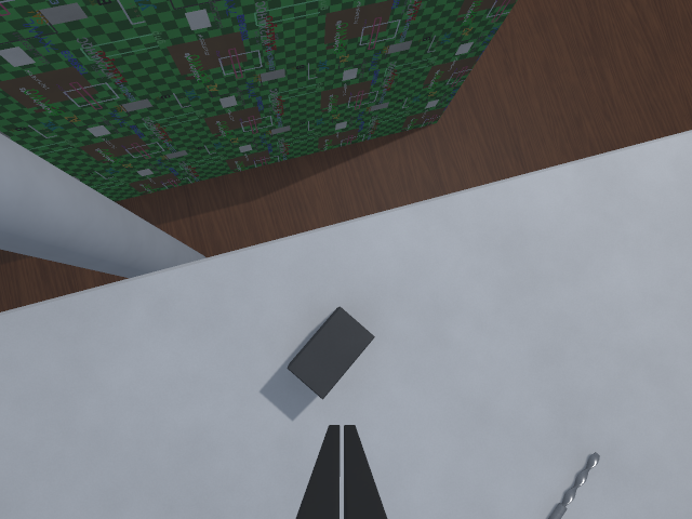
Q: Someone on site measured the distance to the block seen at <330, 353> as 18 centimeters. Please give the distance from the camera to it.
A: 18 centimeters
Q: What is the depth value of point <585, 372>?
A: 21 centimeters
